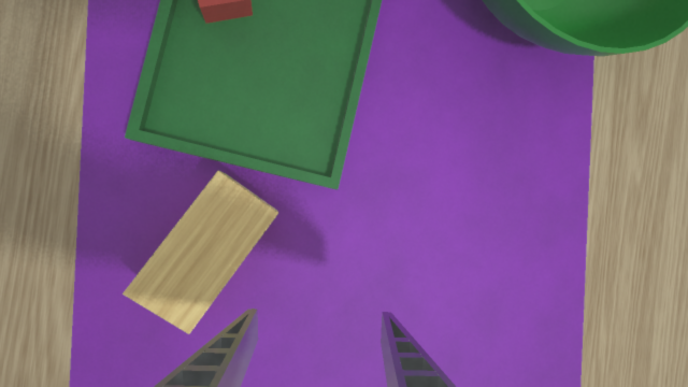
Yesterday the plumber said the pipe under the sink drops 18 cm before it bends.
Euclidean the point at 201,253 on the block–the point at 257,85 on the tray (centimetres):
10.8
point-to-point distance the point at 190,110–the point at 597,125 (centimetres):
30.3
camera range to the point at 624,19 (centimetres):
24.8
